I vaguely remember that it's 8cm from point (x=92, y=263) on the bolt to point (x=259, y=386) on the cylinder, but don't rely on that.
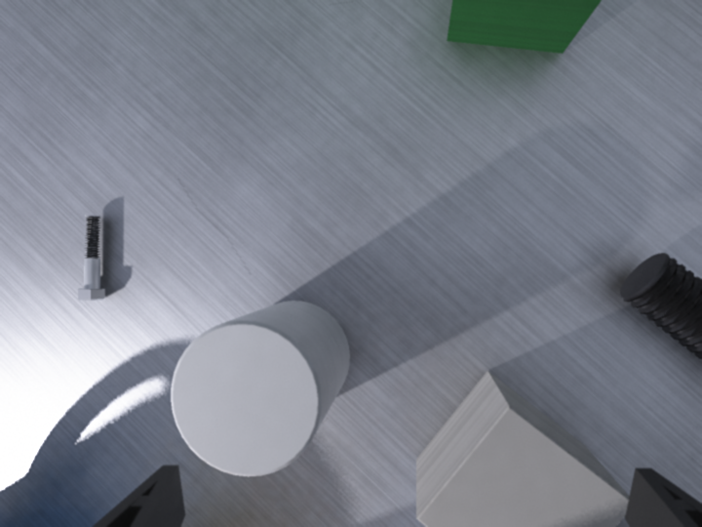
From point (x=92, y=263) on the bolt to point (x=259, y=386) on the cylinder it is 10cm.
